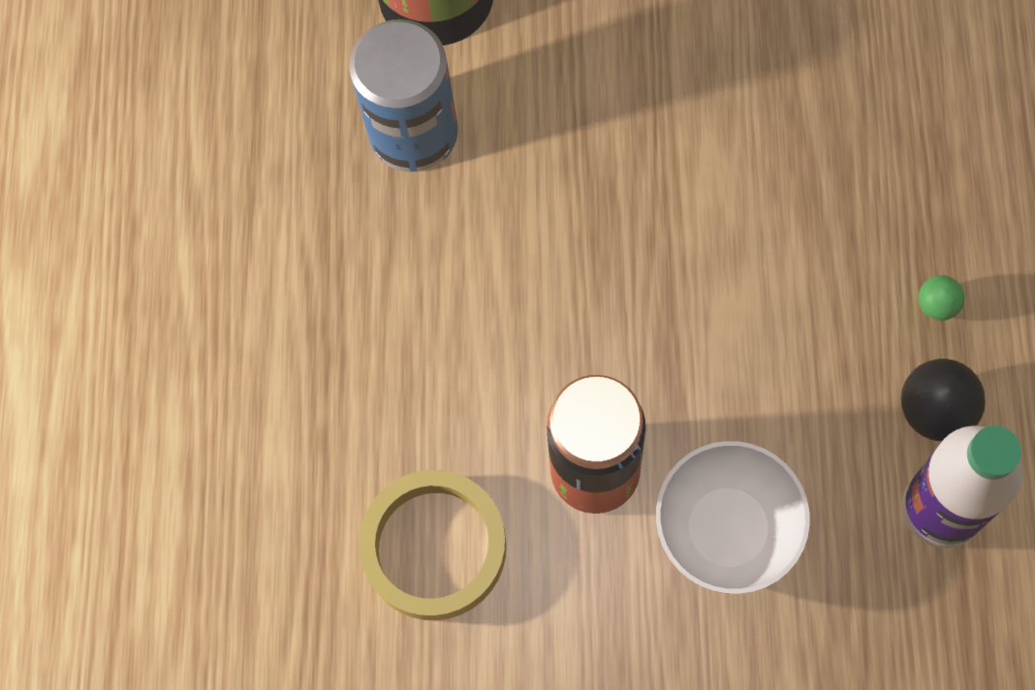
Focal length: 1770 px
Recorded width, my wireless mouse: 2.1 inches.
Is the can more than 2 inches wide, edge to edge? Yes
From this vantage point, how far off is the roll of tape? The depth at the roll of tape is 47.1 inches.
